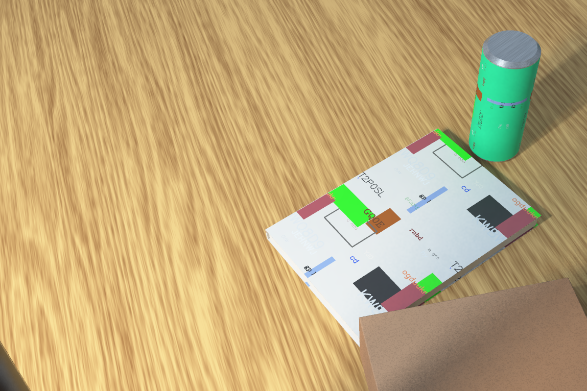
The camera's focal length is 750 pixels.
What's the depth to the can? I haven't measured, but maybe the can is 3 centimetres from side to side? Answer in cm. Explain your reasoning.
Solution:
True span: about 5.1 cm
Edge pixels: (476, 90), (529, 102)
Span in the image = sqrt((529 - 476)^2 + (102 - 90)^2) = 54 px
Depth = focal length * true span / span in the image = 750 * 5.1 / 54 = 70.8 cm
